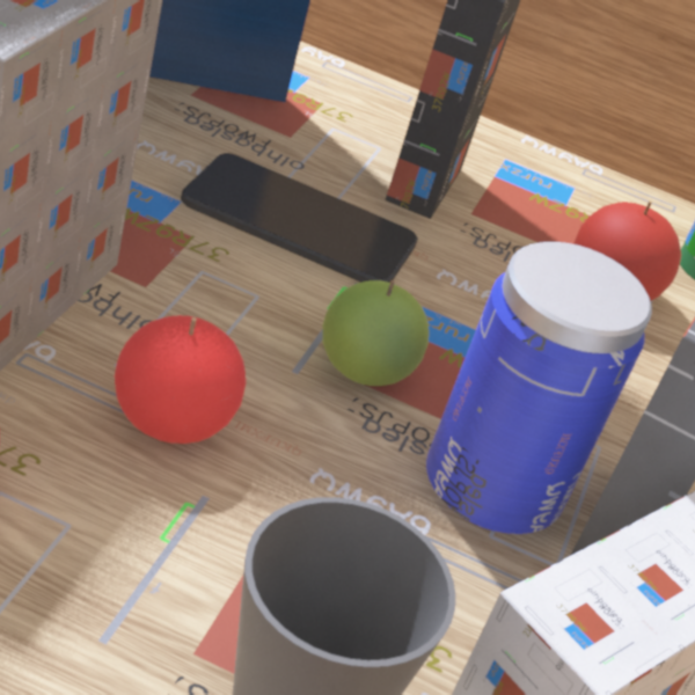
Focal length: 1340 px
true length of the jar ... 16.3 cm
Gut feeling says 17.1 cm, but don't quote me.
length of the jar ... 16.3 cm
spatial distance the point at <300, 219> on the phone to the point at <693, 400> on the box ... 35.5 cm
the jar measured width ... 8.2 cm
